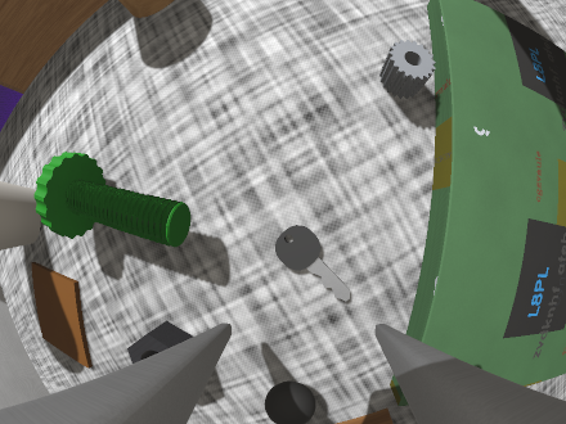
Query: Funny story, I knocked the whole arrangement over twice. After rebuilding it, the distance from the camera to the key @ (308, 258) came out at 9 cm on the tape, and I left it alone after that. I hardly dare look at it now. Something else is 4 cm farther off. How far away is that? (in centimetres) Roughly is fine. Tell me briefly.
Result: It works out to 13 cm.
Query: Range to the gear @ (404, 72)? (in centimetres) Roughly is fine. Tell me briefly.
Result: That's 7 cm.
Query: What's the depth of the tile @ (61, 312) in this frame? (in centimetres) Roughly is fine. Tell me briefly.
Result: That's 11 cm.
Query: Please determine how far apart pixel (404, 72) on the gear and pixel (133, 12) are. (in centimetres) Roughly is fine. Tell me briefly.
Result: Straight line: 15 cm.
